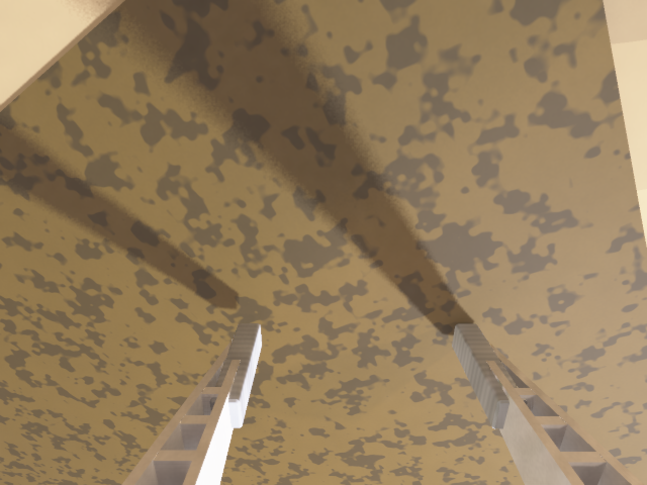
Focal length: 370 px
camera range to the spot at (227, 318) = 4.7 in
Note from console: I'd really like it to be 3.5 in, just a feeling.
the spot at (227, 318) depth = 4.7 in
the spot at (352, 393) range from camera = 5.3 in
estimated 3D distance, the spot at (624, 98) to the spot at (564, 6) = 0.9 in
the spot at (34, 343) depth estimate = 5.3 in
